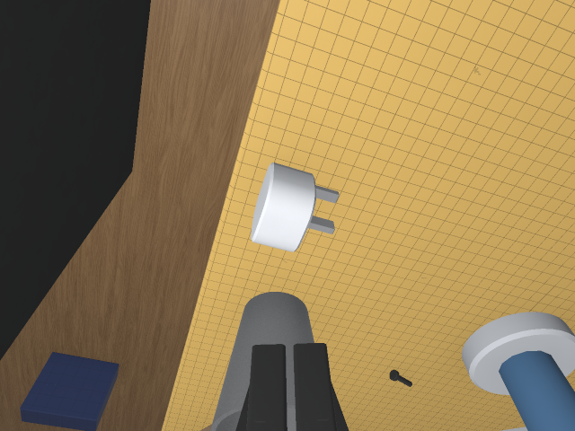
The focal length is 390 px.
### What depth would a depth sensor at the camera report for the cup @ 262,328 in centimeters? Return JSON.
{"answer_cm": 26.6}

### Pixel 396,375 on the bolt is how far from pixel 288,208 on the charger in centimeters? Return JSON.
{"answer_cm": 23.1}

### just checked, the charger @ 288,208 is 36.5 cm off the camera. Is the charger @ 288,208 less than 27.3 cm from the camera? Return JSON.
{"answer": false}

